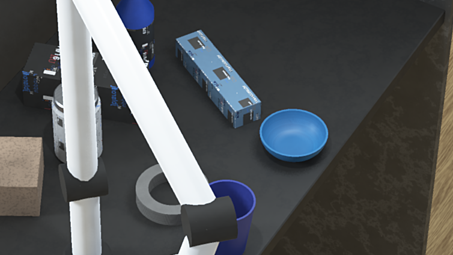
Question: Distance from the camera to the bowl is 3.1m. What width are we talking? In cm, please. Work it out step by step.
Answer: Distance from the camera = 310.0 cm (given)
Endpoints: (260, 135), (327, 135)
Span in pixels = 327 - 260 = 67 px
Focal length: about 2150 px
Actual span = distance from the camera * span in pixels / focal length = 310.0 * 67 / 2150 = 9.7 cm
